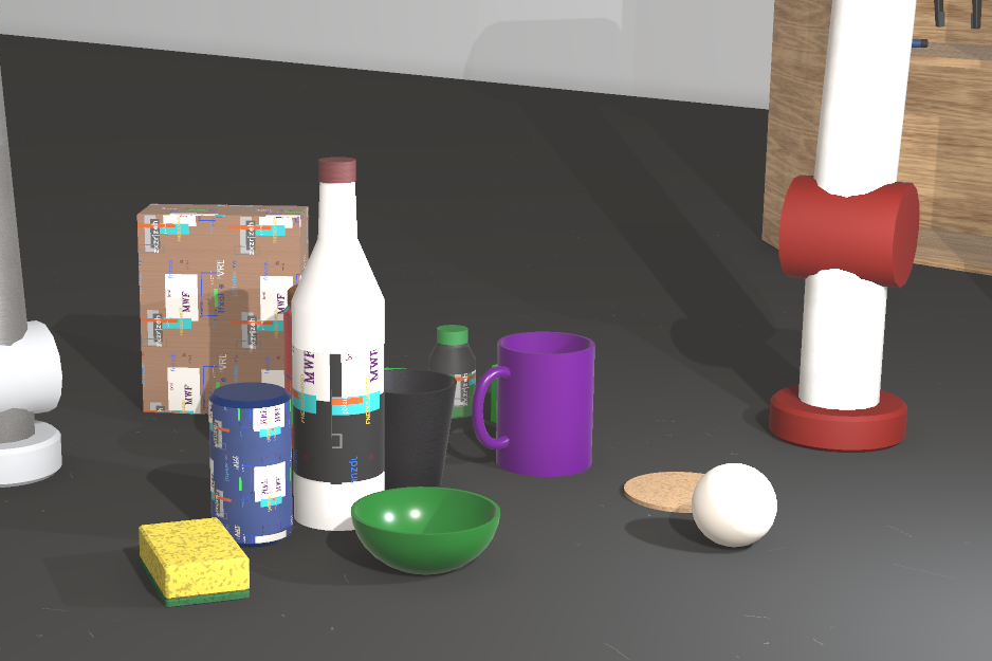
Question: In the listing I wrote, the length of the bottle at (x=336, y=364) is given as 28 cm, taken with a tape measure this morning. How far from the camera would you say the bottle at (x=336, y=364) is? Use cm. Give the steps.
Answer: Real size ~ 28.0 cm (from the question)
Edges: (338, 157), (338, 530)
Size in the image = 530 - 157 = 373 px
Focal length ~ 1910 px
Depth = focal length * real size / size in the image = 1910 * 28.0 / 373 = 143.4 cm
